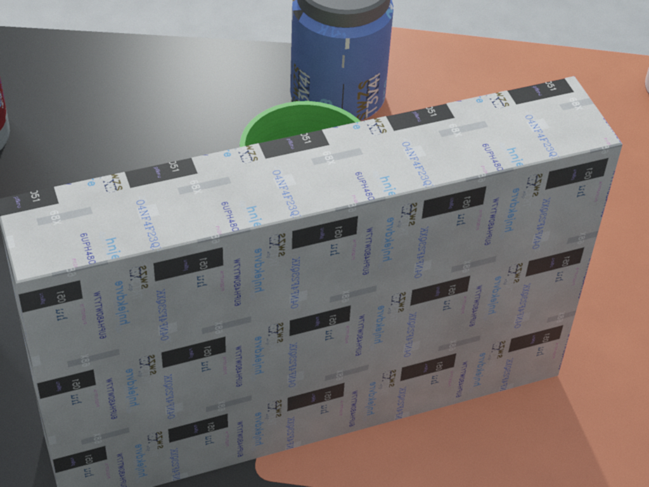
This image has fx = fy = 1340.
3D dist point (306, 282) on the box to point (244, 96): 34cm
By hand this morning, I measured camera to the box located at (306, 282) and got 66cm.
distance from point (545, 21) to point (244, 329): 144cm
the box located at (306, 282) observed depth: 66cm
